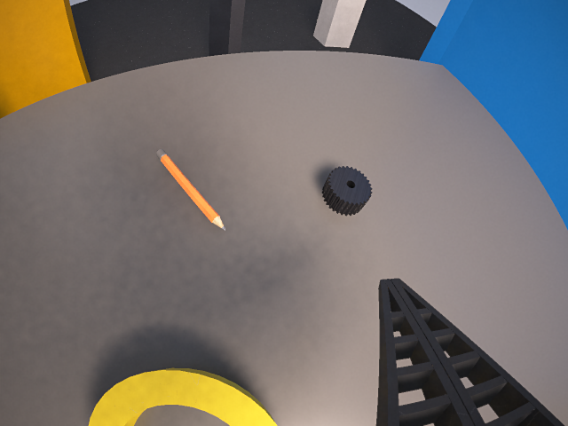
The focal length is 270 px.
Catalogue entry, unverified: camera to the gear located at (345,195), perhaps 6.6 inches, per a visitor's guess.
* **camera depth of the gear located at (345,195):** 7.8 inches.
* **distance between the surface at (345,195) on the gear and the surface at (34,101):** 71 inches.
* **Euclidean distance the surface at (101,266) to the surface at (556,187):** 24.3 inches.
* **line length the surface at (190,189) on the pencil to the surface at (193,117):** 3.5 inches.
